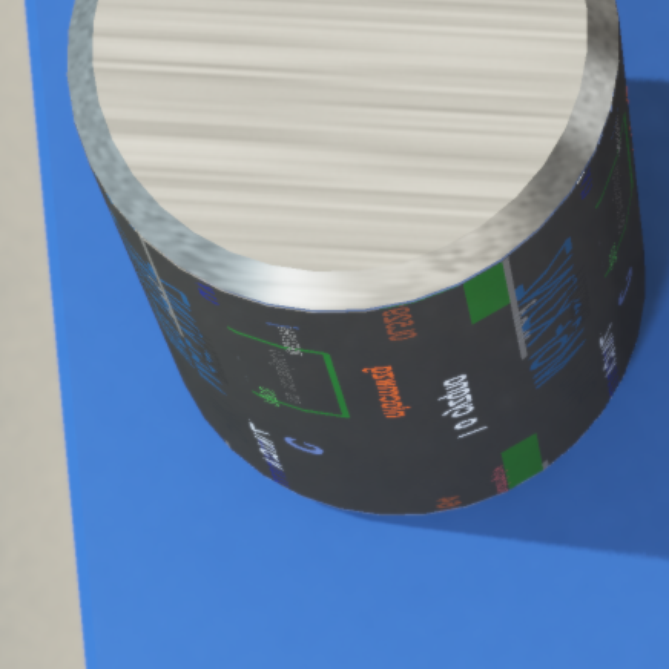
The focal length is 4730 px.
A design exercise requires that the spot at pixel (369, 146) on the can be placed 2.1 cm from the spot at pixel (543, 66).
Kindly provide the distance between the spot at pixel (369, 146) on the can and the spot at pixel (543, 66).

2.5 cm

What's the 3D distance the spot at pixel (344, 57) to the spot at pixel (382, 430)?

6.9 cm

